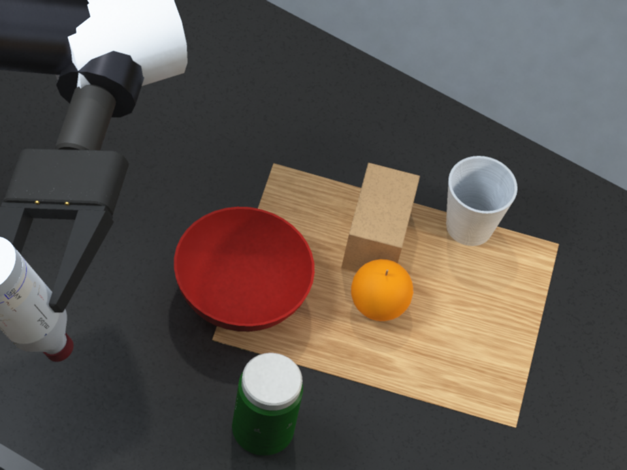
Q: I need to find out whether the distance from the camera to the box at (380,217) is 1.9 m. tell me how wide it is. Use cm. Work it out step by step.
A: Depth ≈ 228.3 cm
Edge pixels: (354, 215), (406, 228)
Size in the image = √((406 − 354)² + (228 − 215)²) = 54 px
Focal length ≈ 1940 px
Actual size = depth × size in the image / focal length = 228.3 × 54 / 1940 = 6.4 cm
